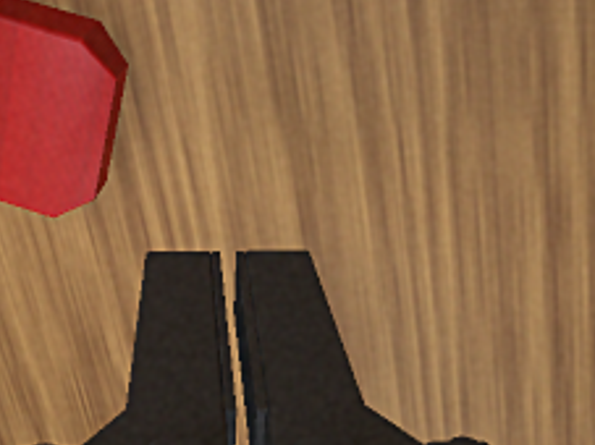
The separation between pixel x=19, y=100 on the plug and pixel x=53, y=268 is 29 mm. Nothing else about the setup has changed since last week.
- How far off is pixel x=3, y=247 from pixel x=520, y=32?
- It comes to 72 mm.
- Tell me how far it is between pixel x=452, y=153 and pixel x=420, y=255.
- 14 mm
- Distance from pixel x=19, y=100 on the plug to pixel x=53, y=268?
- I get 29 mm.
